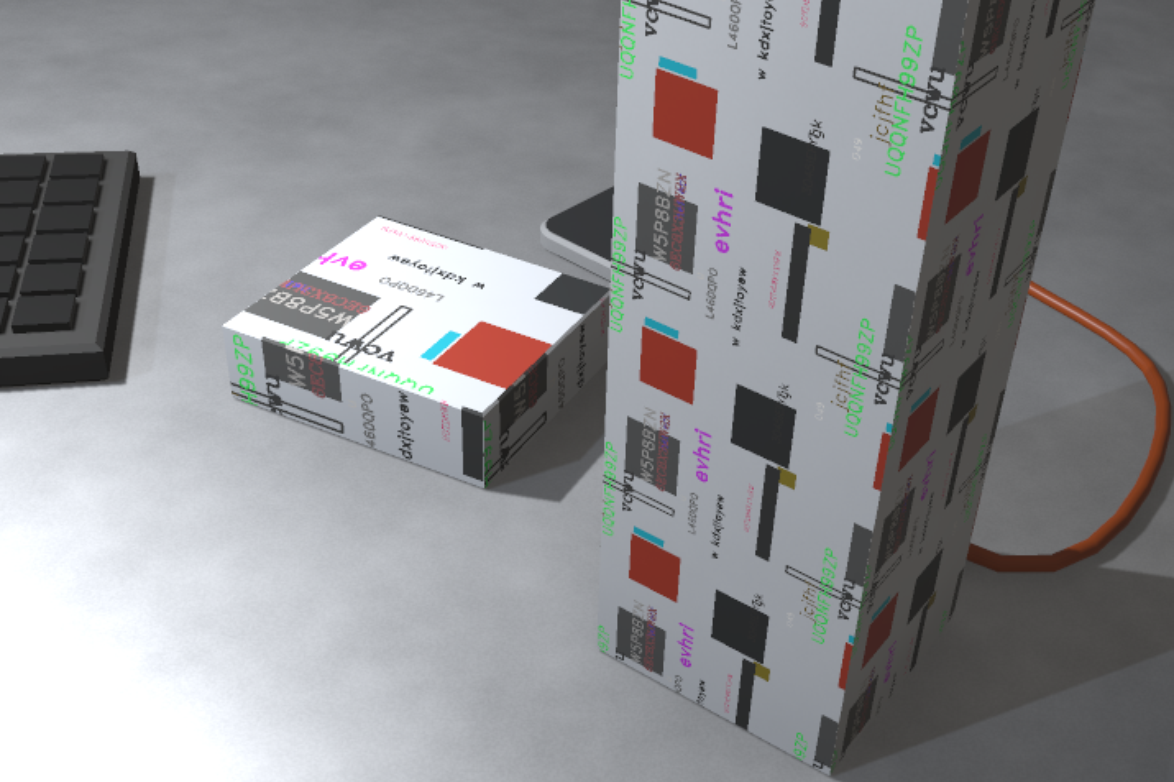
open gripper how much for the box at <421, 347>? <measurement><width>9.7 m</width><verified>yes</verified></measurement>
That 9.7 m doesn't fit this picture. I'd estimate 9.7 cm.
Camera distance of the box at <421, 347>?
It's 43.7 cm away.
